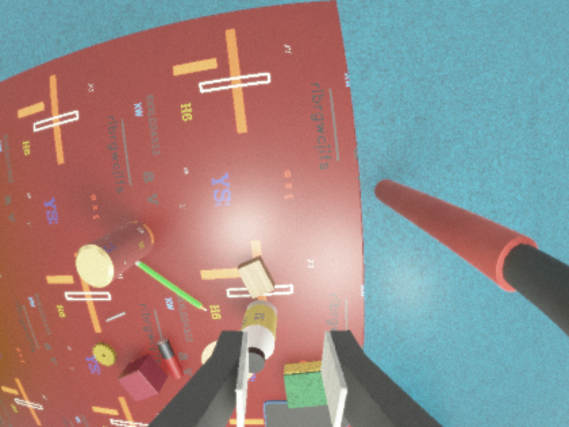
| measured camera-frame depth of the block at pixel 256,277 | 46.4 centimetres |
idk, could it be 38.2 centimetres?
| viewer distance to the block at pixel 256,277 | 46.4 centimetres |
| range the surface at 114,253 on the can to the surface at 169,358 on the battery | 23.1 centimetres |
